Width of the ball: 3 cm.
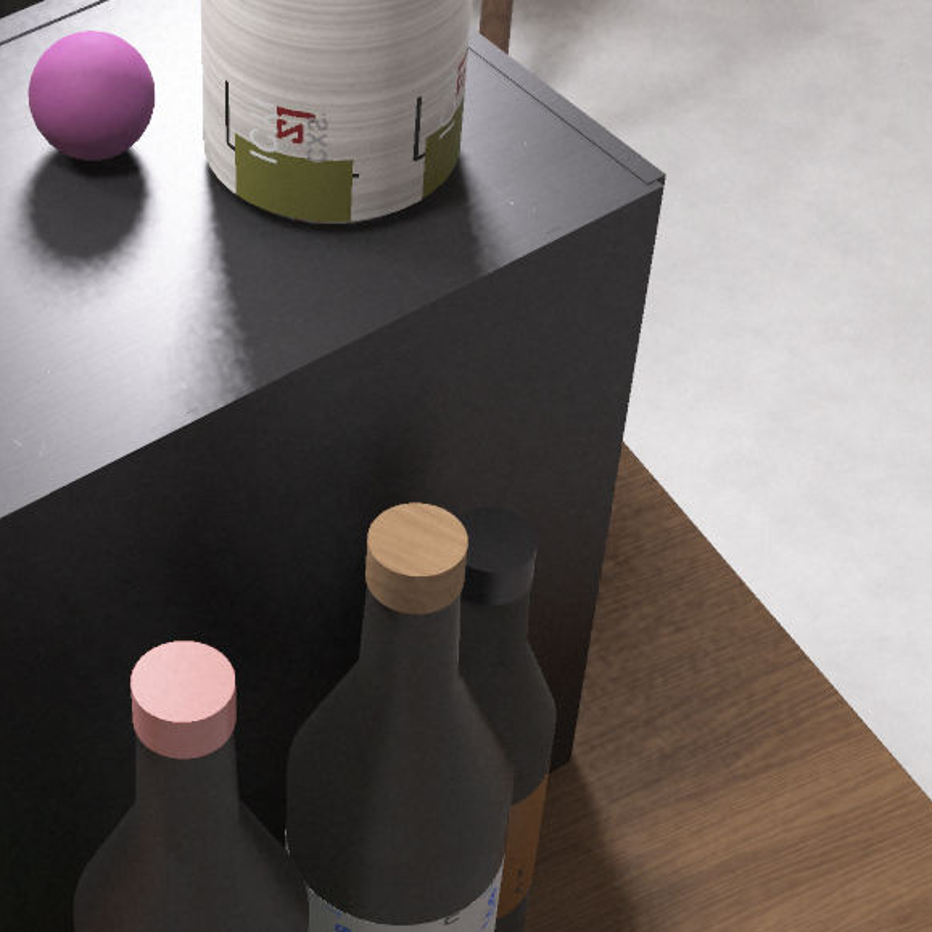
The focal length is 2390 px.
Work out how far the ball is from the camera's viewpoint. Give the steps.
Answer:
Actual size = 3.0 cm (your figure)
Edge pixels: (29, 95), (153, 95)
Size in pixels = 153 - 29 = 124 px
Distance from the camera = focal length * actual size / size in pixels = 2390 * 3.0 / 124 = 57.8 cm
